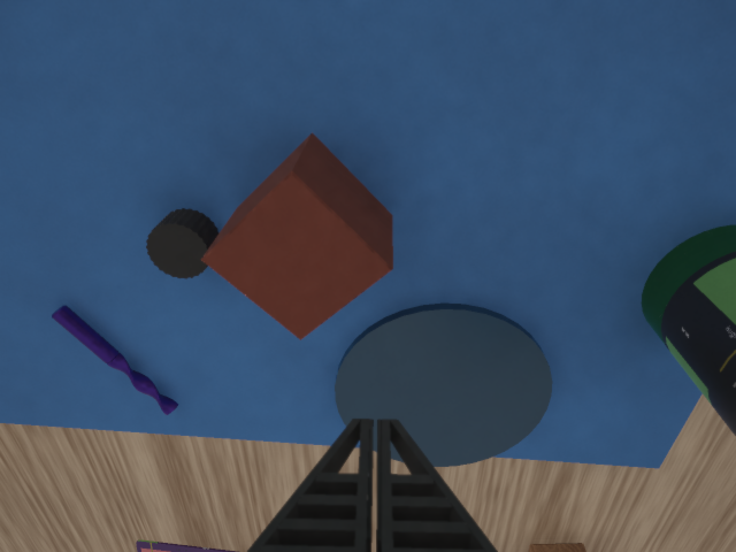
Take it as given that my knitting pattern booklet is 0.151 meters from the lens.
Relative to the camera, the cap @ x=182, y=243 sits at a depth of 0.155 meters.
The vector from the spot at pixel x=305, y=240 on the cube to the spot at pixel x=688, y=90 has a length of 0.118 meters.
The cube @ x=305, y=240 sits 0.125 meters from the camera.
